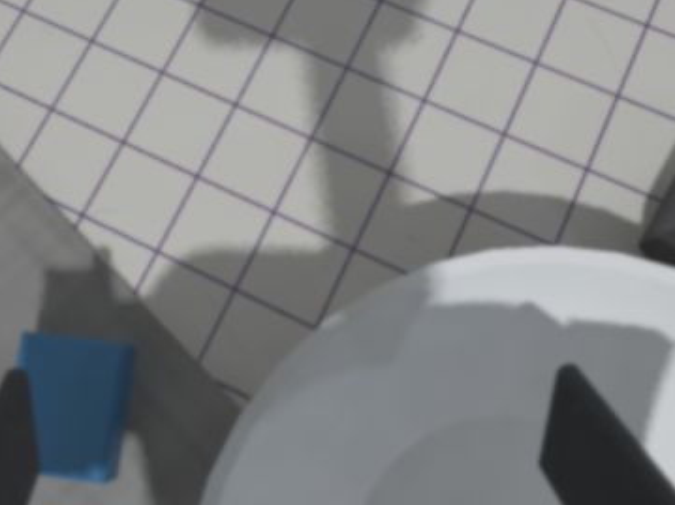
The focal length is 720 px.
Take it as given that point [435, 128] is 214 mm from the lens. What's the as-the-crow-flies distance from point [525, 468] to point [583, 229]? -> Approx. 68 mm.
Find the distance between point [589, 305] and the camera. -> Approx. 171 mm.
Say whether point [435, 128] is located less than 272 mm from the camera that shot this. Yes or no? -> Yes.
